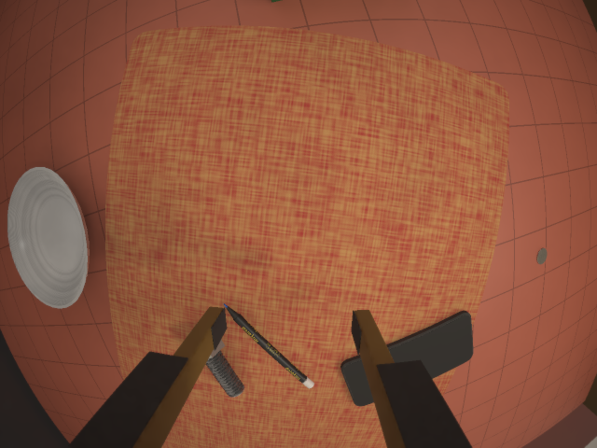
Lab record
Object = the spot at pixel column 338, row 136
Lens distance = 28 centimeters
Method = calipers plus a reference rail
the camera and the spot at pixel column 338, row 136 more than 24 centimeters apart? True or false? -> True
